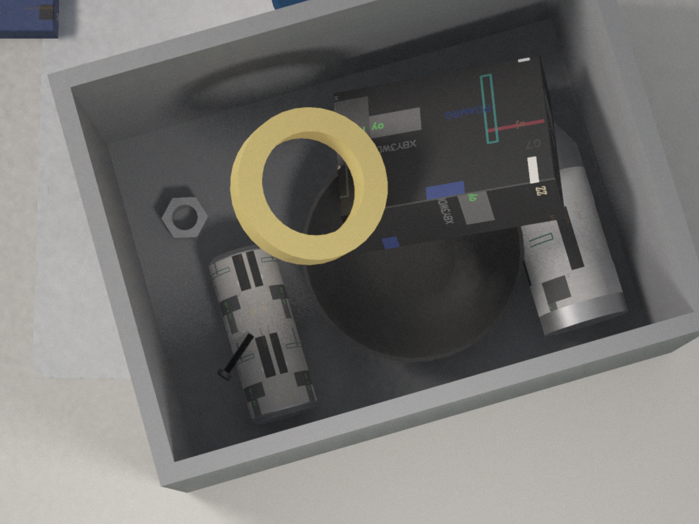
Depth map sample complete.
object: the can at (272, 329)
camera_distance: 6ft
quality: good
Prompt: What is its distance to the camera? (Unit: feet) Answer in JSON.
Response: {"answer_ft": 6}

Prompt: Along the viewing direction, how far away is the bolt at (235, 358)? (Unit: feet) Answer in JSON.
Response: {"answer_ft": 6}

